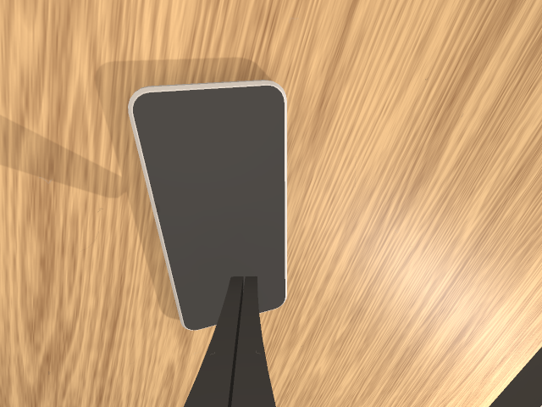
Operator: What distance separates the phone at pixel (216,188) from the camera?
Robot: 0.147 m.
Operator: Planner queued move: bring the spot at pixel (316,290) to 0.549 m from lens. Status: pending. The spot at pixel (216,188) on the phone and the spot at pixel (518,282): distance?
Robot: 0.353 m.
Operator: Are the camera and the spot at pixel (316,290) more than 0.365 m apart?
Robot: No.
